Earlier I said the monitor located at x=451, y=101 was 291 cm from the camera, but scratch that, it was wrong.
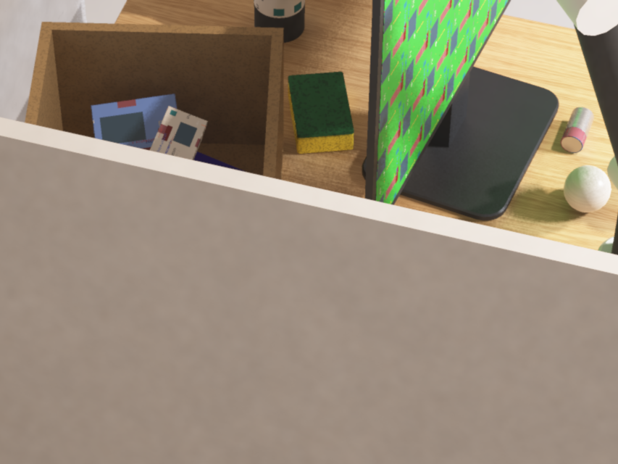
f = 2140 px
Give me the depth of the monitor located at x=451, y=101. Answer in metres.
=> 2.3 meters.
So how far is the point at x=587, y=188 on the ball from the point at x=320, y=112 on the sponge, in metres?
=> 0.32 meters.
